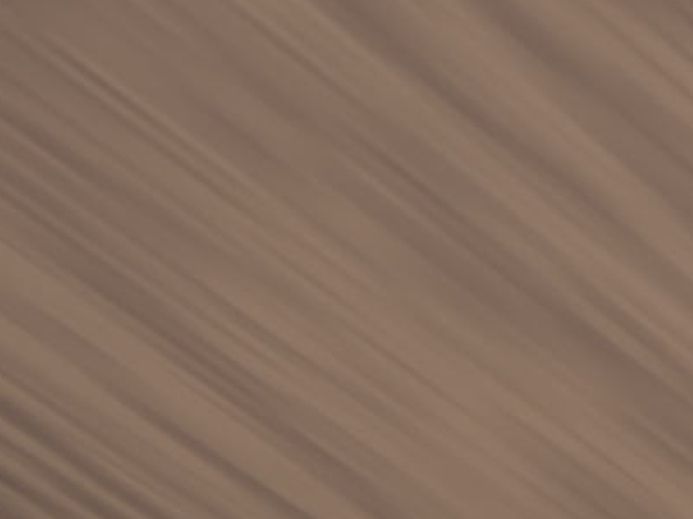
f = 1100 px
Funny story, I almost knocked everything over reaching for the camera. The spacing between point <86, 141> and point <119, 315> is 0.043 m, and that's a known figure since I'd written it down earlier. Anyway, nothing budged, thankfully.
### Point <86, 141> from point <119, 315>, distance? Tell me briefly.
The stated value is 0.043 m.

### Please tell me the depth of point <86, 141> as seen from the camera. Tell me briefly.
It's 0.241 m away.

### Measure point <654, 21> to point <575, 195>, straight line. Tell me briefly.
It comes to 0.041 m.

